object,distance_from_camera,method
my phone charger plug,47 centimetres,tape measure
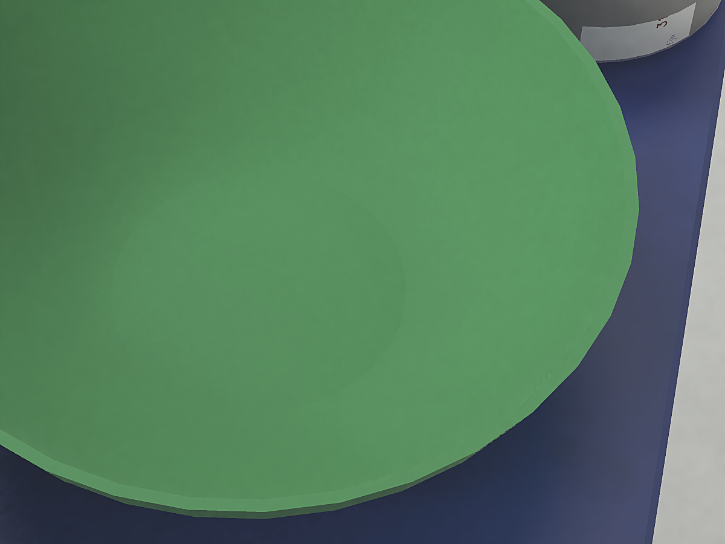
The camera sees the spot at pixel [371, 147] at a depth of 51 centimetres.
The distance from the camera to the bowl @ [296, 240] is 50 centimetres.
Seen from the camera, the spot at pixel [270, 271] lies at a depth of 49 centimetres.
